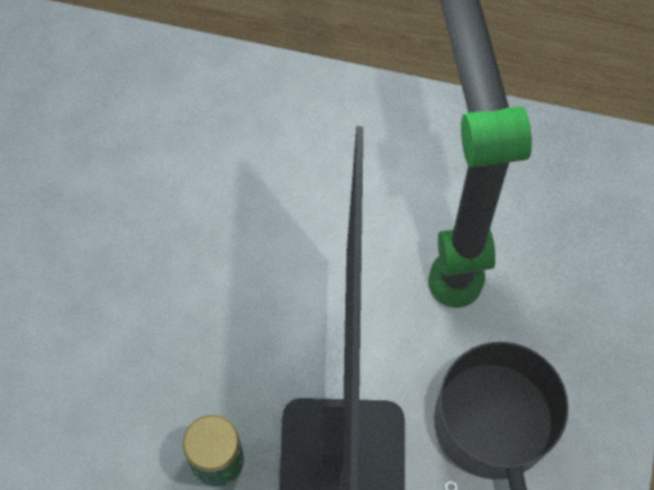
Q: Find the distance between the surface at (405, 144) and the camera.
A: Roughly 171cm.
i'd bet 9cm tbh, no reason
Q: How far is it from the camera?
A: Roughly 171cm.
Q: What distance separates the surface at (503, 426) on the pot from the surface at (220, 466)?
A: Roughly 40cm.
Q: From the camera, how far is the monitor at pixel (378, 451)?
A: Roughly 151cm.
